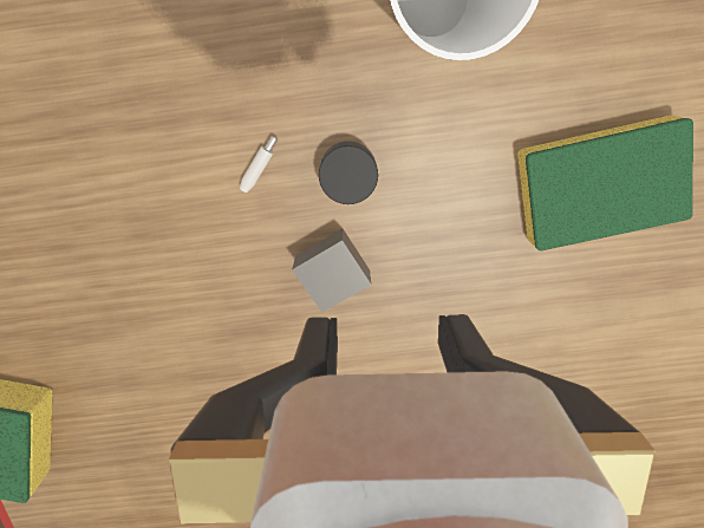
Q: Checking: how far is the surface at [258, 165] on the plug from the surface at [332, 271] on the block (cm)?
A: 9.3
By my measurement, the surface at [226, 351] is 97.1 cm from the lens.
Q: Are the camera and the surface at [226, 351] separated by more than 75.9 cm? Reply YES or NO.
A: YES
